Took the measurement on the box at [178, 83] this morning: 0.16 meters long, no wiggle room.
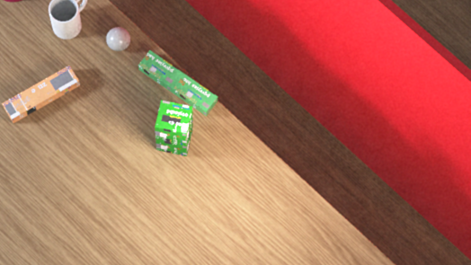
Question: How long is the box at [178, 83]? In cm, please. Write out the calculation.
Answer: Physical size ≈ 16.0 cm, as given
Answer: 16.0 cm
